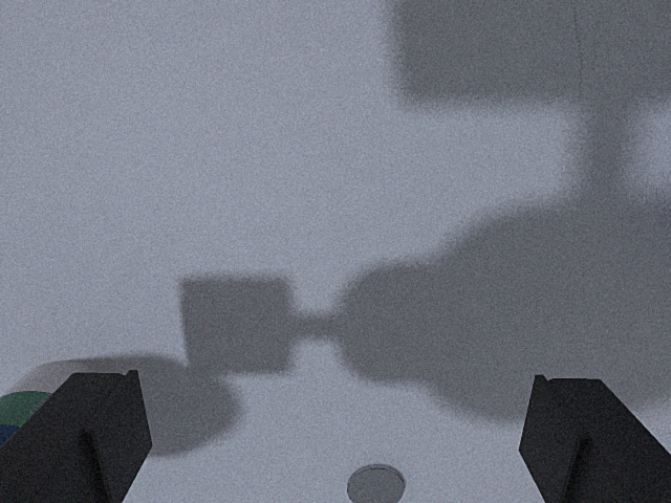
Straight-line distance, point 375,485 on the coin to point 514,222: 4 inches.
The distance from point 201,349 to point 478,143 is 4 inches.
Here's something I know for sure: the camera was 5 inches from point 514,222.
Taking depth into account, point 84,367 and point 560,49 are 7 inches apart.
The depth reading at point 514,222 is 5 inches.
